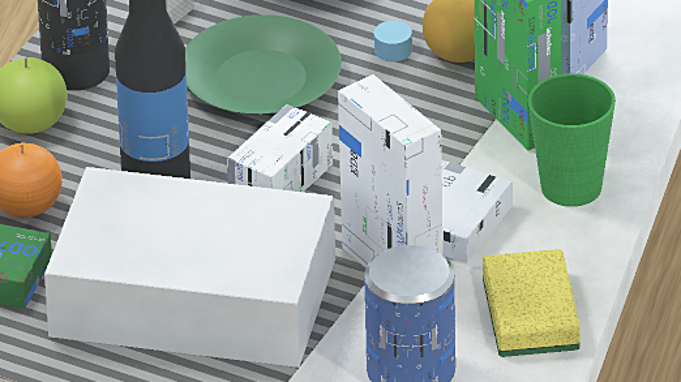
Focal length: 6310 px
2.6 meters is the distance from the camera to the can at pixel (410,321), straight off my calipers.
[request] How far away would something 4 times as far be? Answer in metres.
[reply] 10.4
